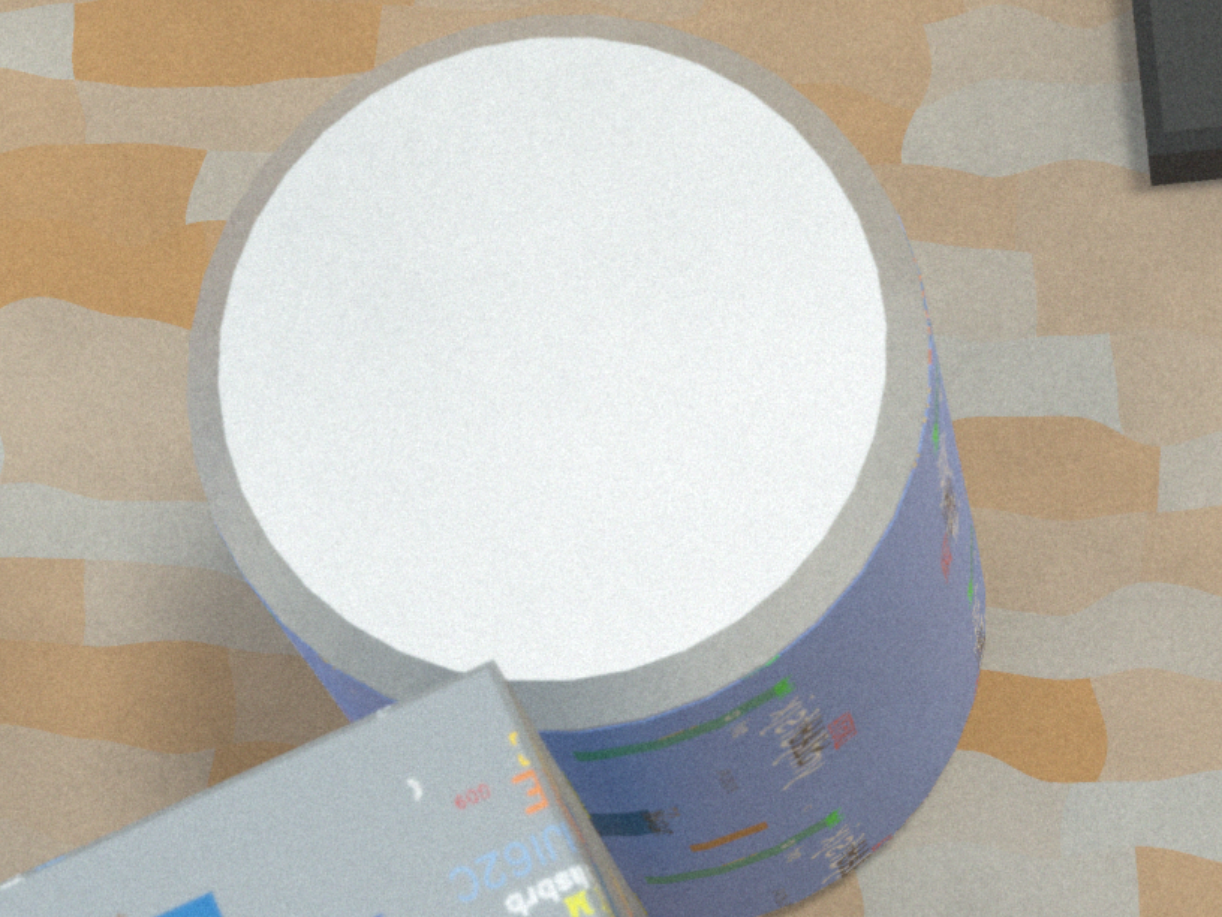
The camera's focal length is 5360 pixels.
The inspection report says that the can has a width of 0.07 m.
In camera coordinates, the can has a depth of 0.5 m.
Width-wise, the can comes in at 0.07 m.
